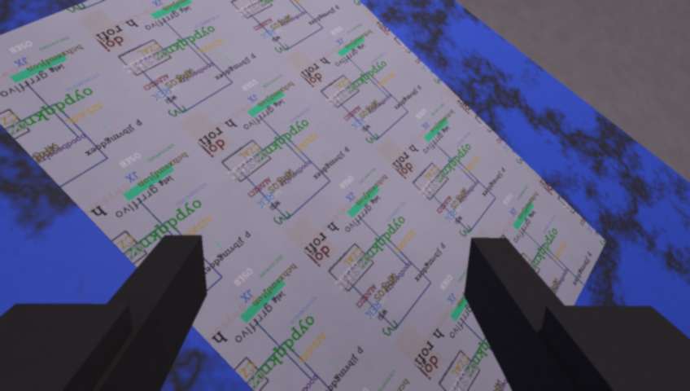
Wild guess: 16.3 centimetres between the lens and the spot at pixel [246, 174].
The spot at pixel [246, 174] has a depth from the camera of 22 centimetres.
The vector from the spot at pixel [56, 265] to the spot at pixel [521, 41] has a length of 189.6 centimetres.
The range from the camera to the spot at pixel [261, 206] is 21.6 centimetres.
